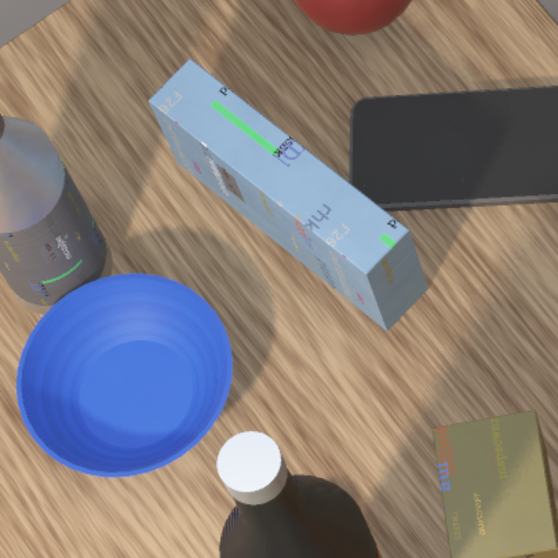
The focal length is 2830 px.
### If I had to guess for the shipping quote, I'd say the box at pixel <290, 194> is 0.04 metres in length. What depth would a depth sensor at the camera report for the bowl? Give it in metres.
Along the camera's viewing axis, the bowl is 1.67 metres out.

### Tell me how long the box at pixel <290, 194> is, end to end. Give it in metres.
The span of the box at pixel <290, 194> along its longest direction is 0.19 metres.

